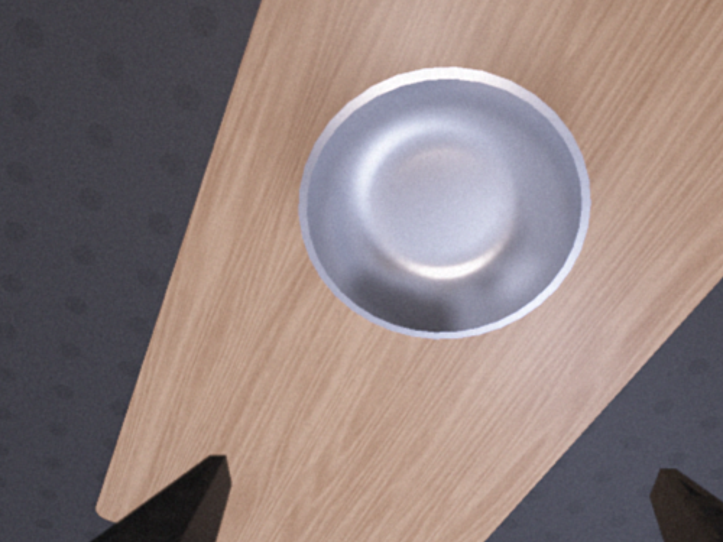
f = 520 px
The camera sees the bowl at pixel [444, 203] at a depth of 20.8 cm.
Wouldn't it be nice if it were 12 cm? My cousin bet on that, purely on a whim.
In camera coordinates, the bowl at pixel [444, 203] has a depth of 20.8 cm.
